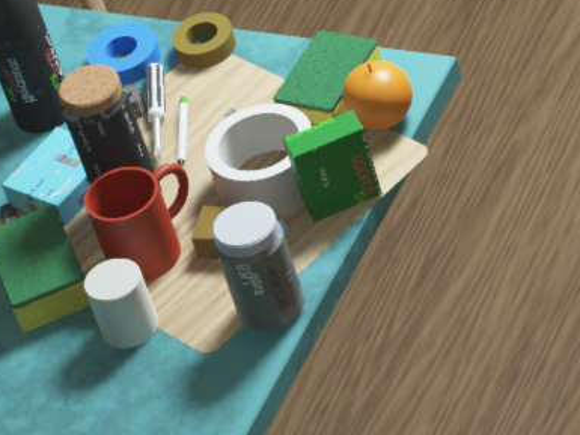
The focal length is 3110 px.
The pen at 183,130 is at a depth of 291 cm.
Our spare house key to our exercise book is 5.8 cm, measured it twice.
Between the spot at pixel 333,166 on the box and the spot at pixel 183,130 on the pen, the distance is 21 cm.
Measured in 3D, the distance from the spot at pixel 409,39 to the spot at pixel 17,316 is 131 cm.
